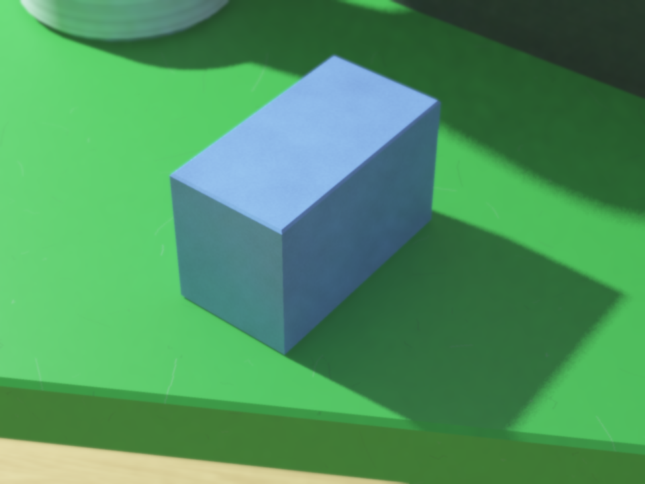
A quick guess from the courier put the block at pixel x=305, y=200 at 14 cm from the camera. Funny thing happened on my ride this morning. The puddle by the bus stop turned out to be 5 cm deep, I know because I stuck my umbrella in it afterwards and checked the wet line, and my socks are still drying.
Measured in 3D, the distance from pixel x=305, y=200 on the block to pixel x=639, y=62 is 19 cm.
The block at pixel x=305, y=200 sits 37 cm from the camera.
